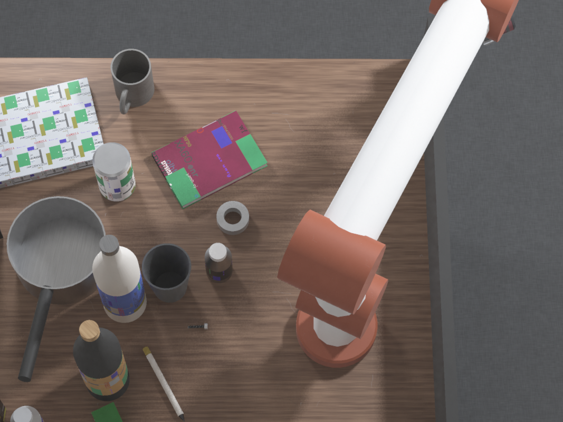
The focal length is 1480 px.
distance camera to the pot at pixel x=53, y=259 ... 2.64 m
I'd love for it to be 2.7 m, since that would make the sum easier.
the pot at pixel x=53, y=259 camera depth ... 2.64 m
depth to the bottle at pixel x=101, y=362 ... 2.36 m
